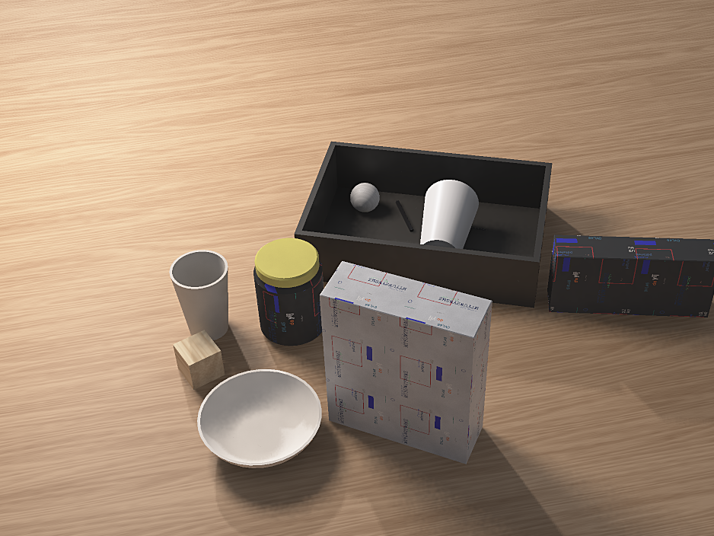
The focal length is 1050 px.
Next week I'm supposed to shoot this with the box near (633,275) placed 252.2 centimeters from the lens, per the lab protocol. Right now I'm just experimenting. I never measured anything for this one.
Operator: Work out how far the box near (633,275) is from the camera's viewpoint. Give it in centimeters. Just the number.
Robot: 123.5
